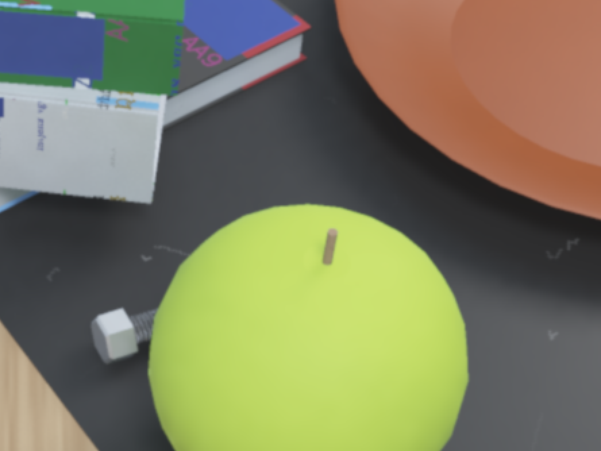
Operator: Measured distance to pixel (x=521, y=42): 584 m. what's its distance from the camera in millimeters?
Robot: I think there's been a mix-up: it looks like 584 mm, not 584 m.
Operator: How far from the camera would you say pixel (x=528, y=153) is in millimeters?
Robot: Around 538 mm.
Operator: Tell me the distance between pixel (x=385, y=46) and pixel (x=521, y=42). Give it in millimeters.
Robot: Straight line: 55 mm.
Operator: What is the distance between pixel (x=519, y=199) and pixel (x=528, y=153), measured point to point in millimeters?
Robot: Around 15 mm.
